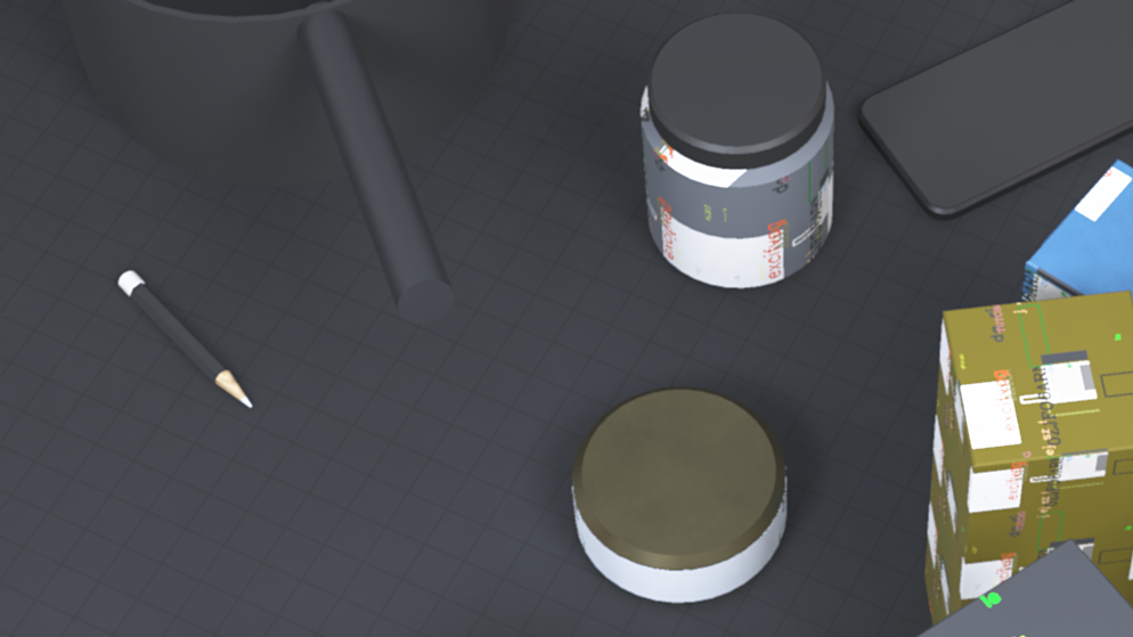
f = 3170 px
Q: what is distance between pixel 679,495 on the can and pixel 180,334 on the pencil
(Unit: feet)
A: 0.8
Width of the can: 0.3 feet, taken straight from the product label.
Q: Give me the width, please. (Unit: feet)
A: 0.3
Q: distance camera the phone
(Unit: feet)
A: 5
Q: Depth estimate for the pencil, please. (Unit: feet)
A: 4.8
